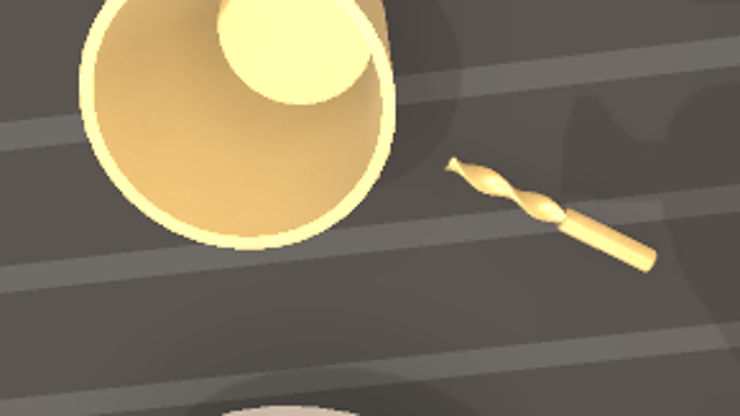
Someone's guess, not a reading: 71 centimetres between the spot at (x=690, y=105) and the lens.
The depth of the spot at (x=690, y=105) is 36 centimetres.
